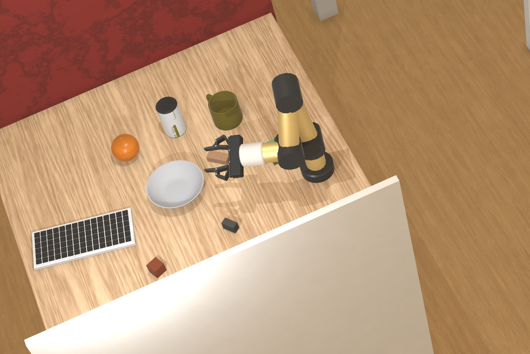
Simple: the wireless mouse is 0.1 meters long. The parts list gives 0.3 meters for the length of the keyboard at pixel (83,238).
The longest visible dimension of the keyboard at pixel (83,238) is 0.3 meters.
